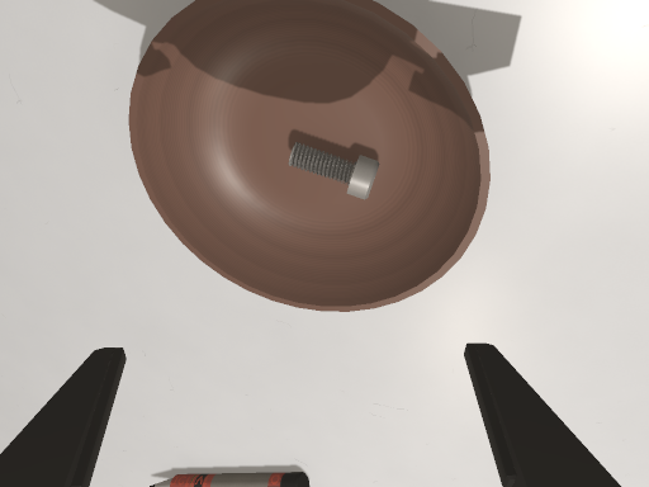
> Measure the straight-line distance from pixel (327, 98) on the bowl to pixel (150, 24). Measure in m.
0.073 metres
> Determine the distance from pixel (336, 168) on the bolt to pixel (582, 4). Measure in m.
0.096 metres
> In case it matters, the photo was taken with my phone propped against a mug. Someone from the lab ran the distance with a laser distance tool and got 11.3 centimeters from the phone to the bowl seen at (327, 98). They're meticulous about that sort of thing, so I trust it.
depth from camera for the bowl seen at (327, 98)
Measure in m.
0.113 metres
